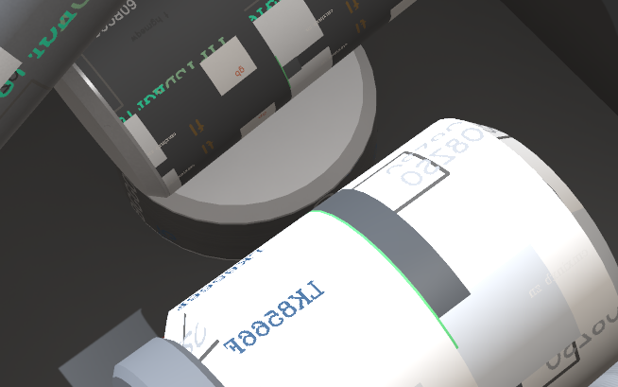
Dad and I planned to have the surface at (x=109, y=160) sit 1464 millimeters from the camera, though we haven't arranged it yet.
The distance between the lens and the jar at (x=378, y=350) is 386 millimeters.
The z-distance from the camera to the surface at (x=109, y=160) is 567 millimeters.
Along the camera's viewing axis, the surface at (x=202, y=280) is 547 millimeters out.
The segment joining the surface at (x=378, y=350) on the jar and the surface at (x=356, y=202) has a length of 42 millimeters.
